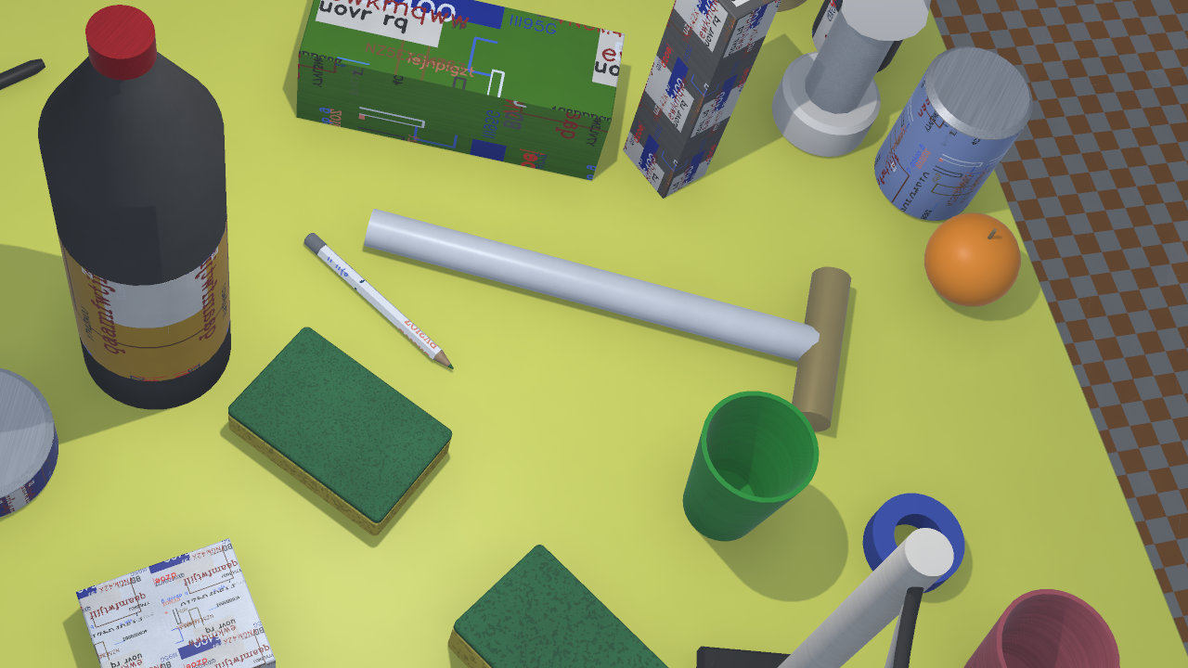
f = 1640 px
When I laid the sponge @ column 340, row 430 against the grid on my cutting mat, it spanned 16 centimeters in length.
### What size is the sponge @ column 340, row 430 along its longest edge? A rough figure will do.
No need to estimate: it's 16 centimeters.

